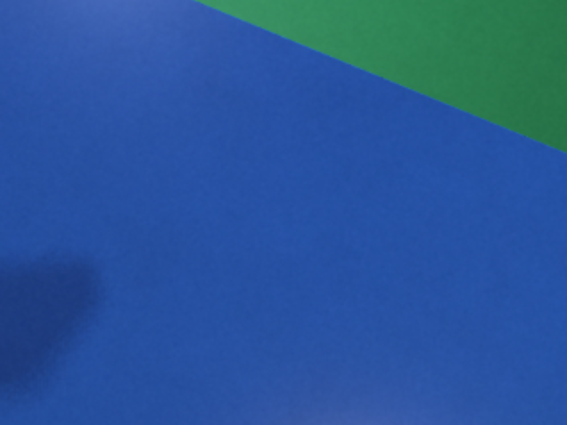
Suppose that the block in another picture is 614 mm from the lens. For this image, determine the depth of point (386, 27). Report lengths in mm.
1400 mm.
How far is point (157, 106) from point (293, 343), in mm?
140 mm.
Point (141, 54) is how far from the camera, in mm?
345 mm.
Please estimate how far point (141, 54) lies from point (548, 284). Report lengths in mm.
248 mm.
